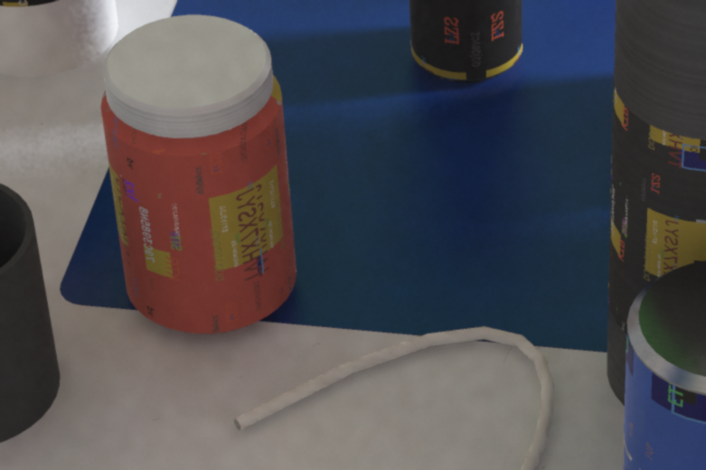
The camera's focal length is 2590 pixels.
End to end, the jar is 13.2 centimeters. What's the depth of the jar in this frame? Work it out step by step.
Real size = 13.2 cm (given)
Edges: (179, 16), (224, 331)
Size in the image = sqrt((224 - 179)**2 + (331 - 16)**2) = 318 px
Distance = focal length * real size / size in the image = 2590 * 13.2 / 318 = 107.5 cm
